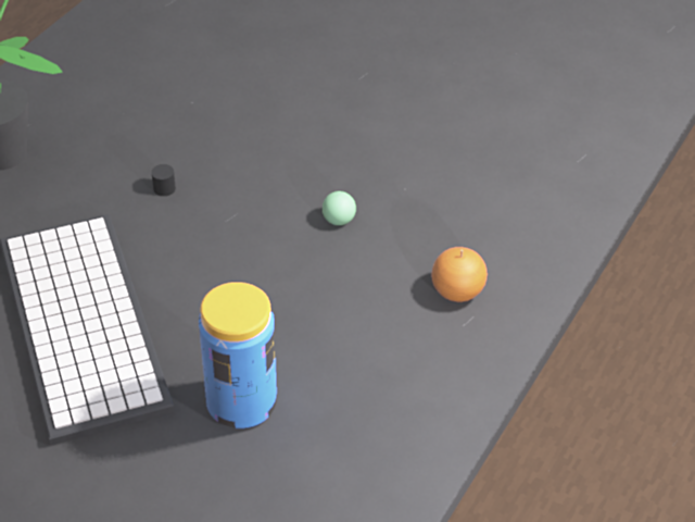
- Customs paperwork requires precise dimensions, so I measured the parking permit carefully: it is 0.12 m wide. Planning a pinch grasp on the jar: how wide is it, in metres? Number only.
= 0.07
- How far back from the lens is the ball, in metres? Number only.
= 1.54
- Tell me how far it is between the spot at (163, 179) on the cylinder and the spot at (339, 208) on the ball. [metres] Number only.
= 0.22
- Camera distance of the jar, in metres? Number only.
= 1.27
